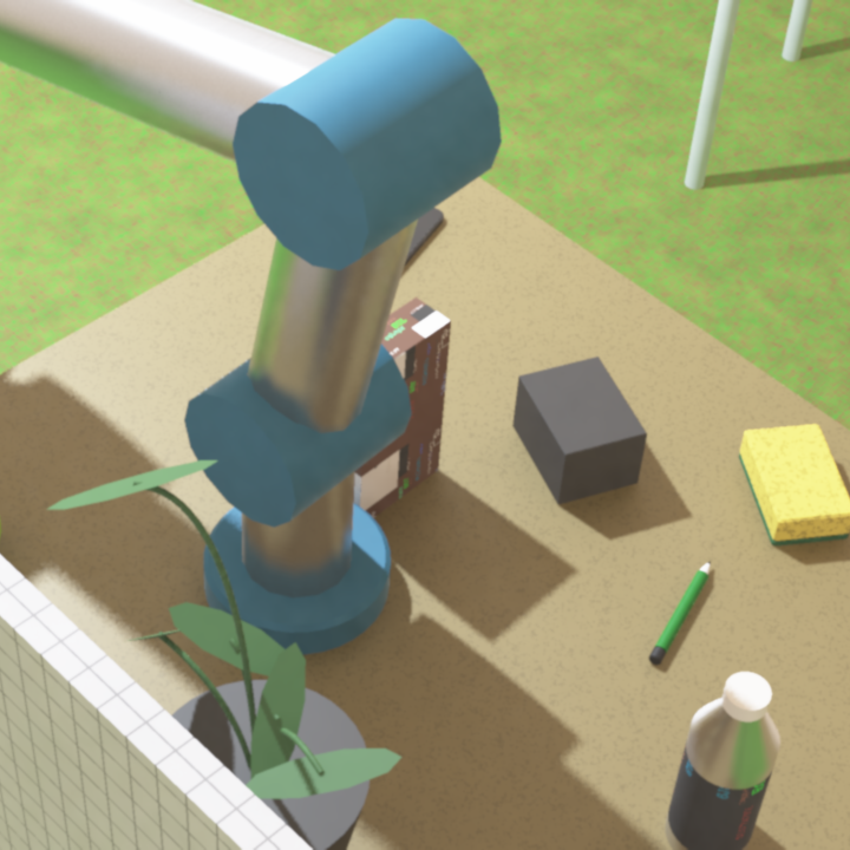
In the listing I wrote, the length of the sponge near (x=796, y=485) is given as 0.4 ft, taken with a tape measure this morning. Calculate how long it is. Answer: 0.4 ft
